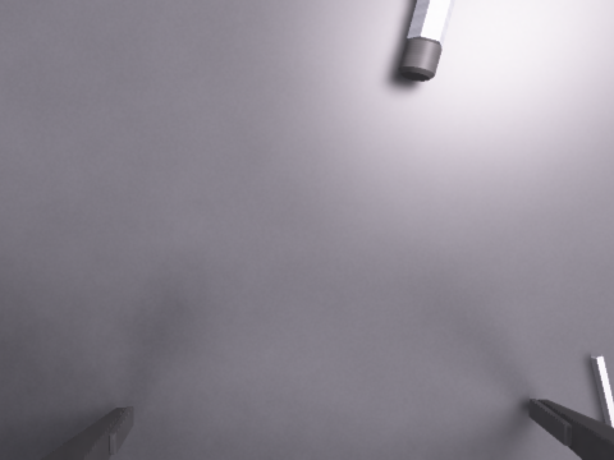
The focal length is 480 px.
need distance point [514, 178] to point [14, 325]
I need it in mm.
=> 143 millimetres
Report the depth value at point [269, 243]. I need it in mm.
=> 129 millimetres
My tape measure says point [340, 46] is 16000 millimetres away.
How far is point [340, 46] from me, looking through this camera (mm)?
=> 16000 millimetres can't be right. It looks like about 126 millimetres.
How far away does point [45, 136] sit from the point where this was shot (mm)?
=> 122 millimetres
